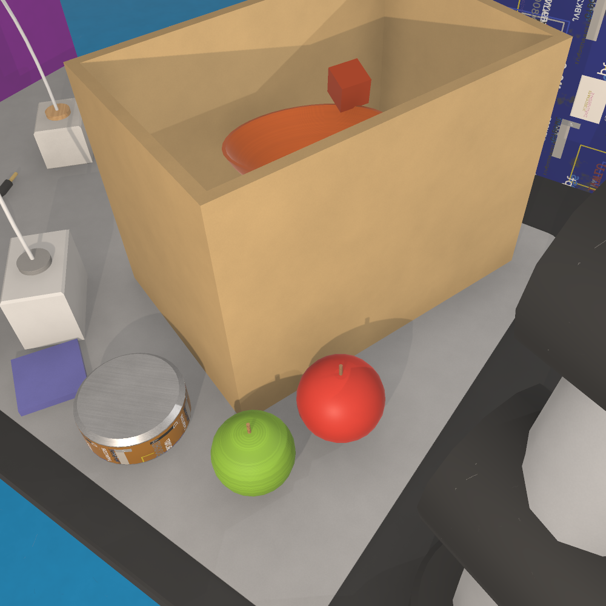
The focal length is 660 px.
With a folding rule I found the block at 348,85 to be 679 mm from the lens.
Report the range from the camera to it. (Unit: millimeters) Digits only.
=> 679
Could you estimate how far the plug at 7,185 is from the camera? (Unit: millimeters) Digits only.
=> 912
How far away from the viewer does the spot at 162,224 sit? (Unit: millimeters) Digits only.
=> 558
